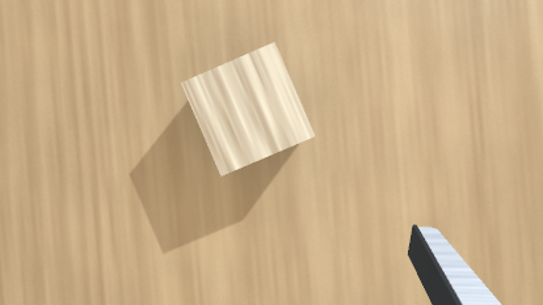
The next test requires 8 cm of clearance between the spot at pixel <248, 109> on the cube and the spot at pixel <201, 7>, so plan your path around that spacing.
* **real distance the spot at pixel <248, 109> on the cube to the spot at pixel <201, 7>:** 6 cm
